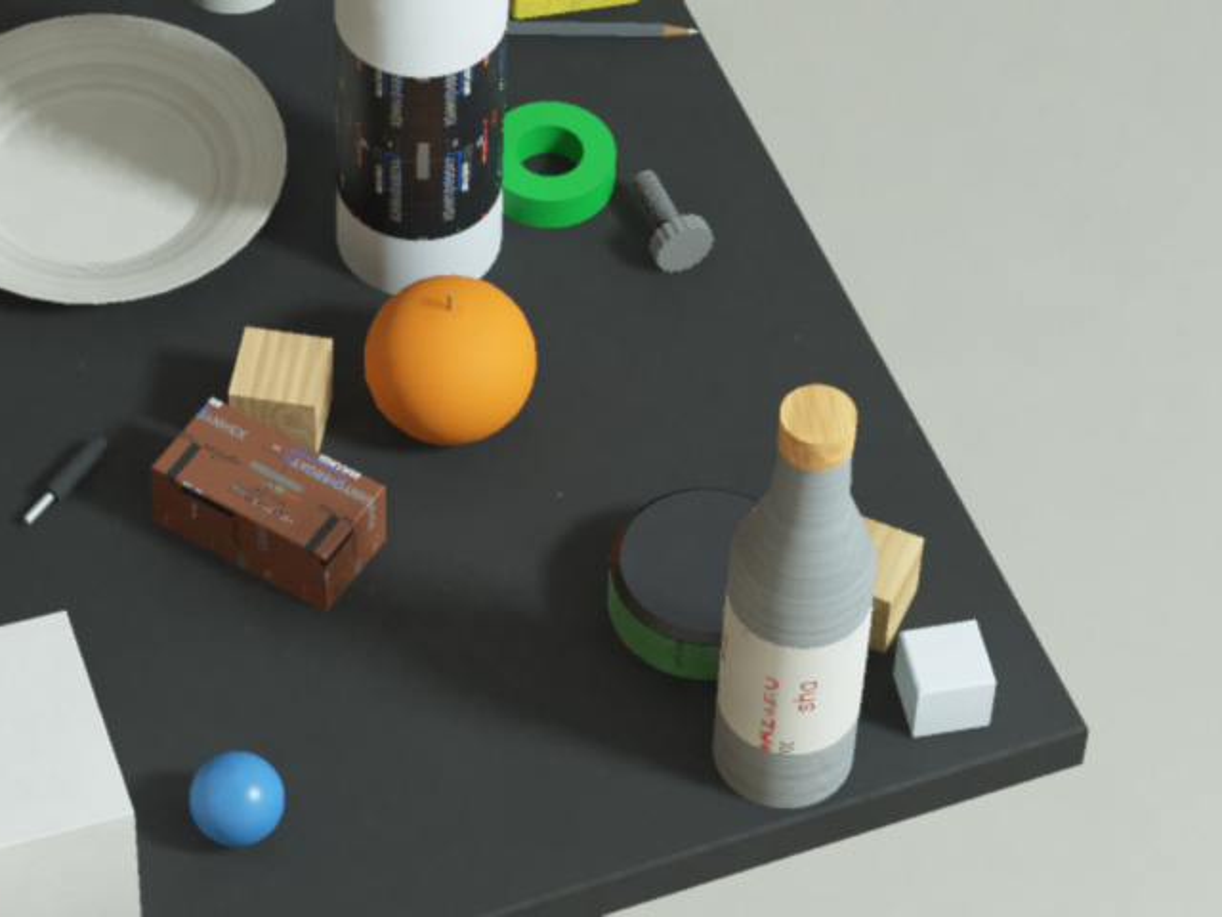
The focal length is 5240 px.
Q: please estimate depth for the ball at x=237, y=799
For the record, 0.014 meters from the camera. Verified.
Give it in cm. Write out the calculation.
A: 0.014 meters can't be right, so I'll go by the picture.
Physical span ≈ 3.9 cm
Opposite edges: (203, 832), (269, 766)
Apparent span = √((269 − 203)² + (832 − 766)²) = 93 px
Distance from the camera = focal length × physical span ÷ apparent span = 5240 × 3.9 ÷ 93 = 219.7 cm
